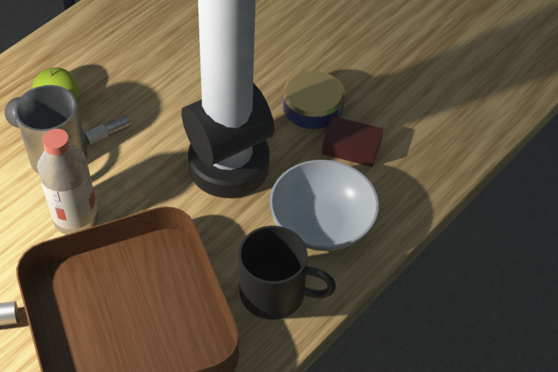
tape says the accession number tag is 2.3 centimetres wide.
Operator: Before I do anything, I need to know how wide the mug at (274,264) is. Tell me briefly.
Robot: Edge to edge, the mug at (274,264) spans 8.8 centimetres.
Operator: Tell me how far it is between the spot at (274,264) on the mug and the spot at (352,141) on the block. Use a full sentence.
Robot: A string stretched from the spot at (274,264) on the mug to the spot at (352,141) on the block would measure 20.8 centimetres.
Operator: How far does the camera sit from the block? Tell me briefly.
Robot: Measured from the camera, the block is 124.3 centimetres away.
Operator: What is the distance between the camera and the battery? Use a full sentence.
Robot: Seen from the camera, the battery lies at a depth of 128.4 centimetres.
